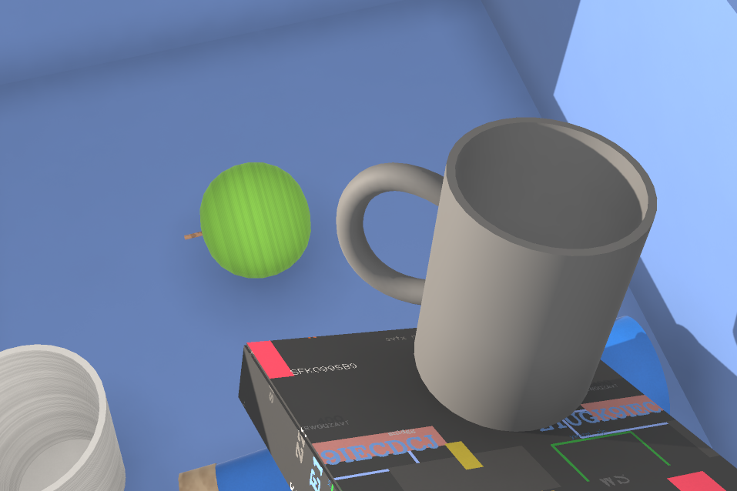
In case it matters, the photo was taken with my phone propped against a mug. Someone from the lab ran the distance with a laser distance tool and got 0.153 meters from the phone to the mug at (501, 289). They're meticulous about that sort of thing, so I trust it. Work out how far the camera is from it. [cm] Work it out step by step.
Distance = 15.3 cm (given)
Answer: 15.3 cm
